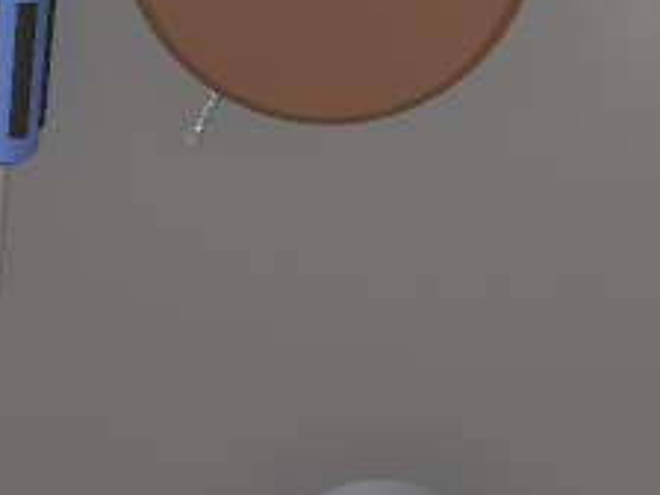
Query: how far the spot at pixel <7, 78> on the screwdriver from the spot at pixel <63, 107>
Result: Straight line: 24 millimetres.
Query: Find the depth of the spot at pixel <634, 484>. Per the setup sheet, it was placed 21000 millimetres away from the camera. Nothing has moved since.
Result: 21000 millimetres can't be right. It looks like about 310 millimetres.
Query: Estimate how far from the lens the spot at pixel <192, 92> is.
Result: It's roughly 235 millimetres from the lens.
